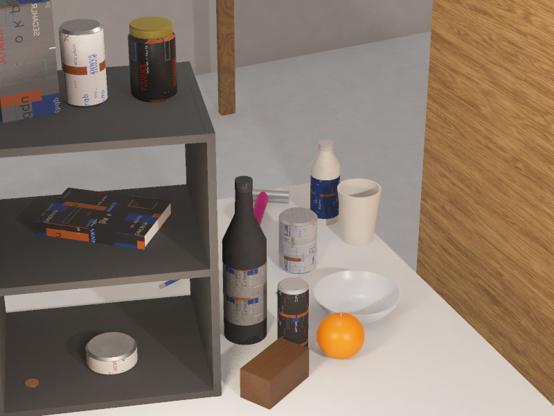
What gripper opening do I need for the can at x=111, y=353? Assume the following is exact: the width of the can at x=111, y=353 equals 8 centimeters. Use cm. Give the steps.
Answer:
Real span = 8.0 cm (your figure)
No estimate is needed, so the answer is 8.0 cm.
